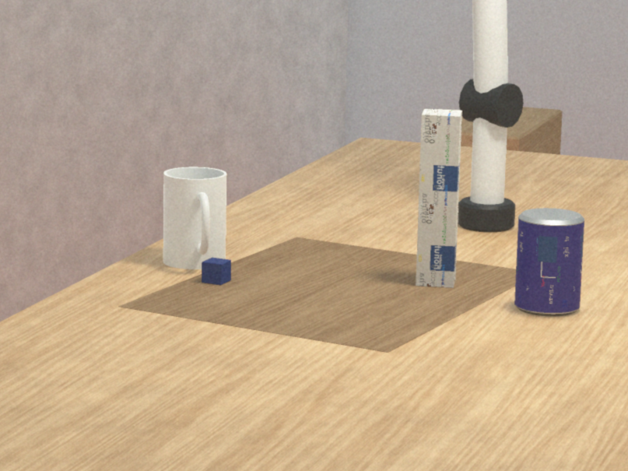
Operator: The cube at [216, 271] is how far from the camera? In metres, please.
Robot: The cube at [216, 271] sits about 2.49 m away.
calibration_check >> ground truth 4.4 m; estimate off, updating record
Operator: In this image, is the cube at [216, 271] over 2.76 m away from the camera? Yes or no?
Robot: Yes
